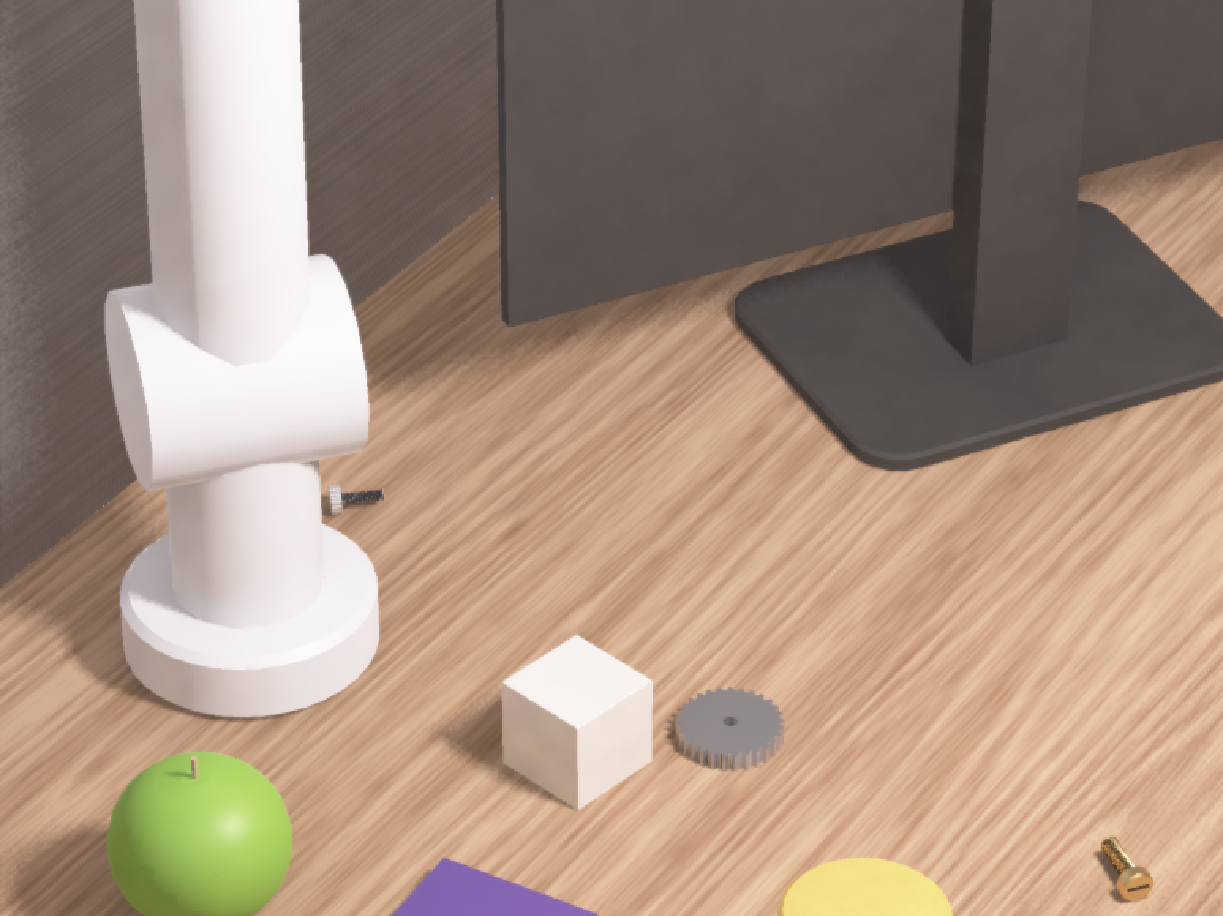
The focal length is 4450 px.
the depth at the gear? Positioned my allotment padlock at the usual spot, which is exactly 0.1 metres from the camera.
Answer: 1.97 metres
